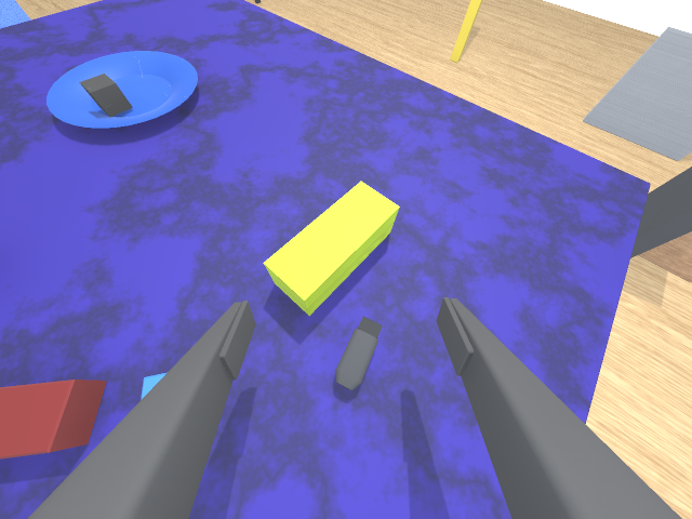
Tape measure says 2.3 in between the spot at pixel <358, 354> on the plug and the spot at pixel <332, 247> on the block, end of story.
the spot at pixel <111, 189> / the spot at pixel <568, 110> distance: 88.6 in
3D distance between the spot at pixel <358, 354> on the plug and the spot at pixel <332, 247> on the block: 2.3 in
